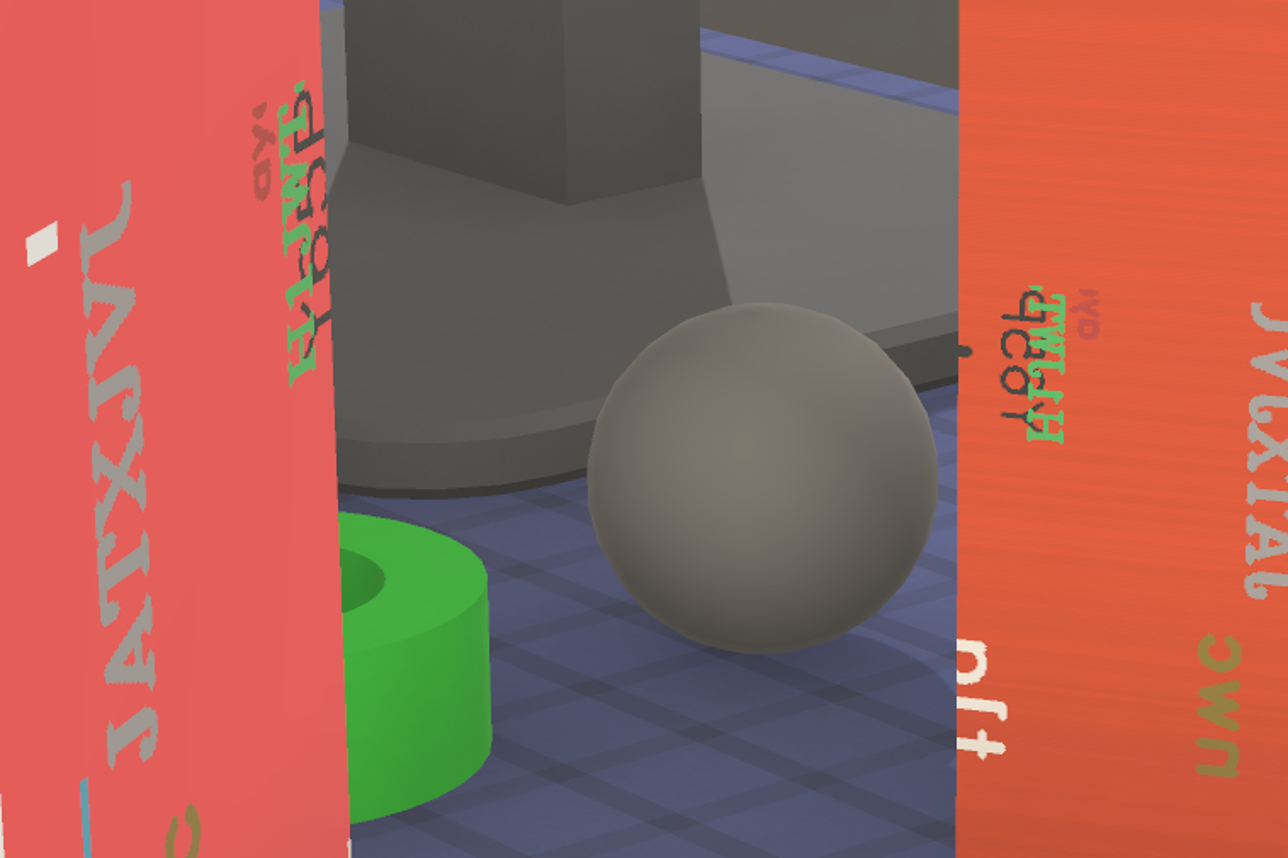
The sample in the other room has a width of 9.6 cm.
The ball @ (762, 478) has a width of 3.9 cm.
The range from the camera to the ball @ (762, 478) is 56.7 cm.
